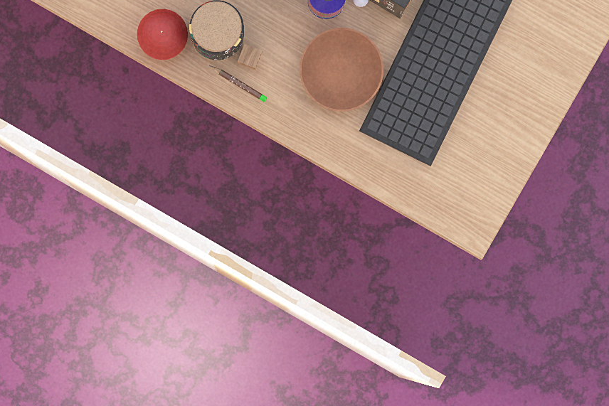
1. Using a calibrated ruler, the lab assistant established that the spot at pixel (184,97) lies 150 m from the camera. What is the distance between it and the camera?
It looks closer to 6.05 m, so I'd double-check that 150 m.
